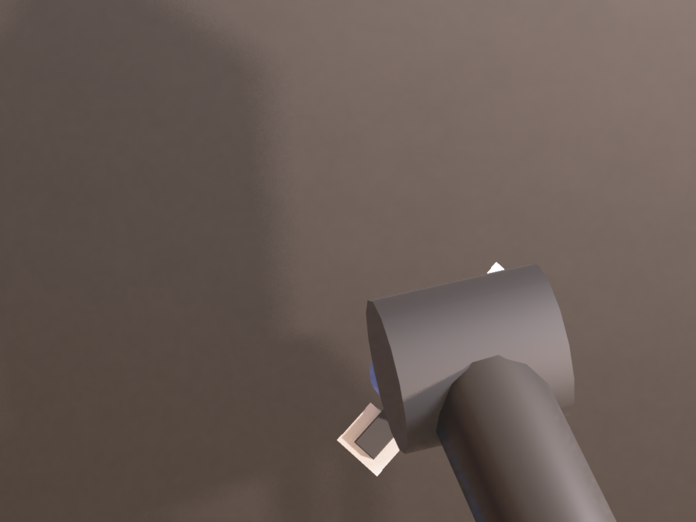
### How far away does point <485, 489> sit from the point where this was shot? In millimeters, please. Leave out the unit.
722

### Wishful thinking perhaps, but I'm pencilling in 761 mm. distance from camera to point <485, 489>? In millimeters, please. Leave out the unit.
722

